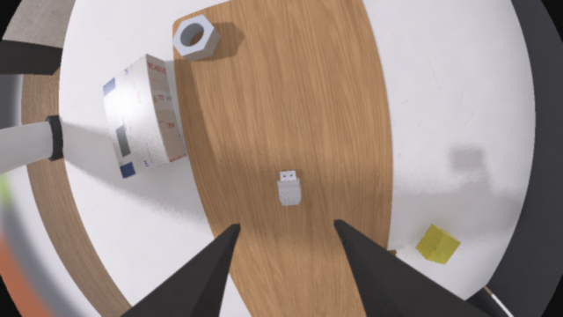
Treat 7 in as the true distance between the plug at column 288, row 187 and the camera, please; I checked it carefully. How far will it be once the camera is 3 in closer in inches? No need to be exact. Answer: 4 in
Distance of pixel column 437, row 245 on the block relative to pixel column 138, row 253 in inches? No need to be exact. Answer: about 18 in
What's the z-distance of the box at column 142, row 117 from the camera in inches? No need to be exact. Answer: about 6 in
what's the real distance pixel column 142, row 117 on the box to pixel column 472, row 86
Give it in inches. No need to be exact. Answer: about 16 in
